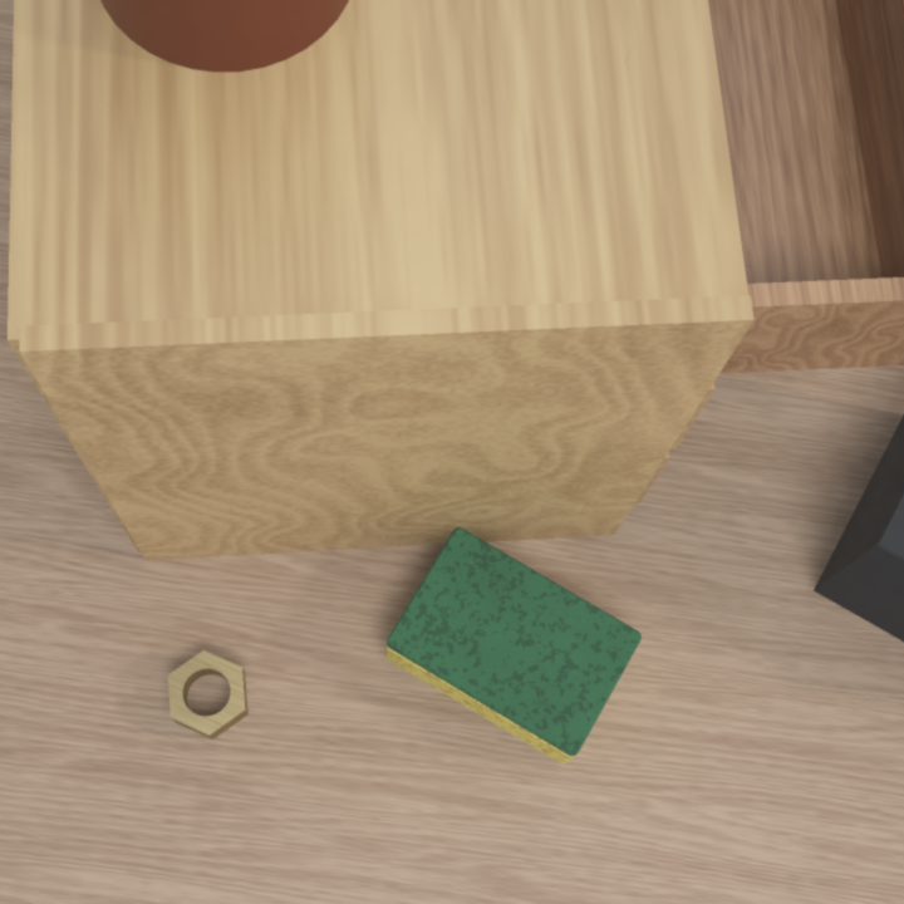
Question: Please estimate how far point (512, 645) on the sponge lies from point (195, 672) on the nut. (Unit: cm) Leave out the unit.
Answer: 13.9

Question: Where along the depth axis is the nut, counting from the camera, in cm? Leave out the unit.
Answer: 65.3

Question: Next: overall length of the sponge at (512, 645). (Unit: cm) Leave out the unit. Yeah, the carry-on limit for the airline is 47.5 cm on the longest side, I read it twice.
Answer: 9.4

